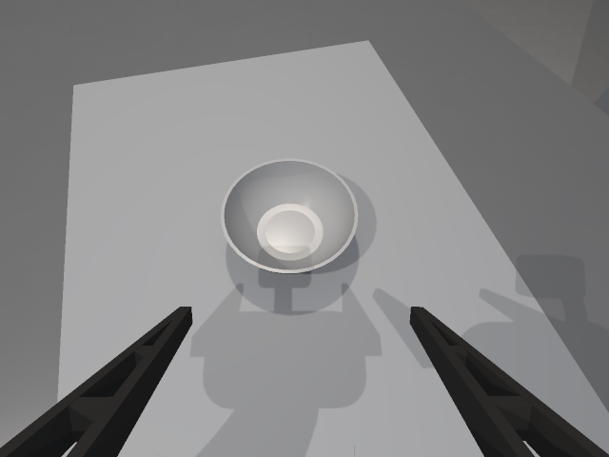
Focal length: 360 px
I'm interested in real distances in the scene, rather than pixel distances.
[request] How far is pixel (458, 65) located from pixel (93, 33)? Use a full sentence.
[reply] A string stretched from pixel (458, 65) to pixel (93, 33) would measure 53 cm.
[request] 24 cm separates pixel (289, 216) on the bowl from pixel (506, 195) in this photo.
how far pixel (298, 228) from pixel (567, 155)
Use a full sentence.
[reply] Measured in 3D, the distance from pixel (298, 228) to pixel (567, 155) is 33.8 cm.
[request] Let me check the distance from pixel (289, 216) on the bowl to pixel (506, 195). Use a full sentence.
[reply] A straight line from pixel (289, 216) on the bowl to pixel (506, 195) would be 24 cm long.
